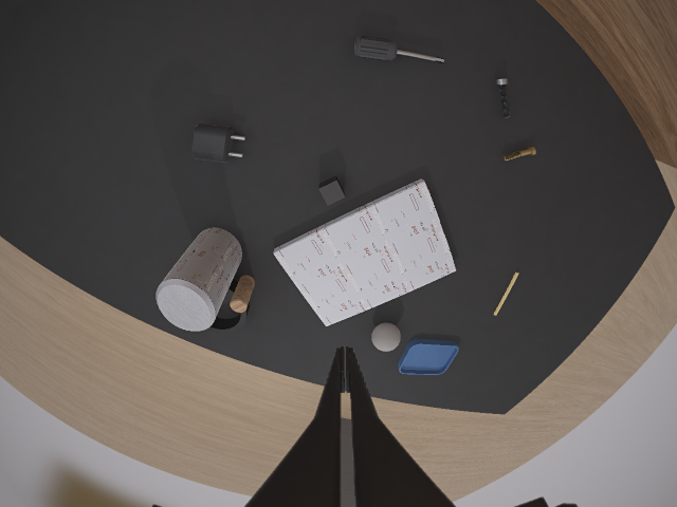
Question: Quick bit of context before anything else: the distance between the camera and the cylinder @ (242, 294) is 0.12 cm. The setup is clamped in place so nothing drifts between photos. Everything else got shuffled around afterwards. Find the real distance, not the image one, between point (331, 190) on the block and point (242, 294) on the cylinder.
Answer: 16.5 cm

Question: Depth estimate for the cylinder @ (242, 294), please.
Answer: That 0.12 cm doesn't fit this picture. I'd estimate 35.1 cm.

